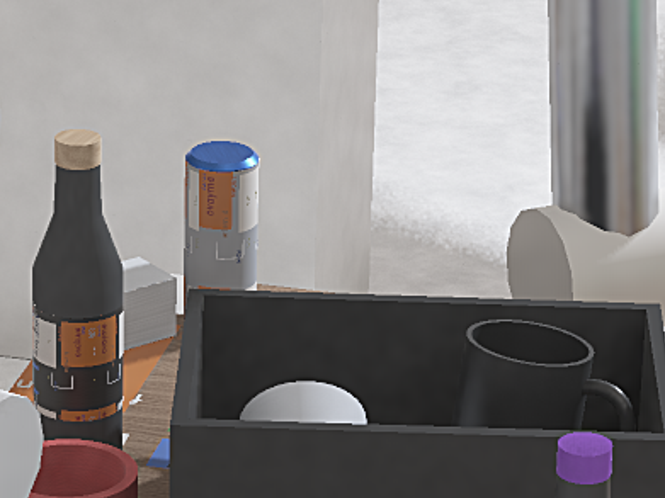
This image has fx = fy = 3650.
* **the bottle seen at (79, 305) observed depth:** 2.41 meters
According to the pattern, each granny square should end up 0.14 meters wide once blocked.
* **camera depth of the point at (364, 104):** 4.58 meters
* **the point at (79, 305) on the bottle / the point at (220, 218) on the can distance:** 0.25 meters
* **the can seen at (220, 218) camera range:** 2.63 meters
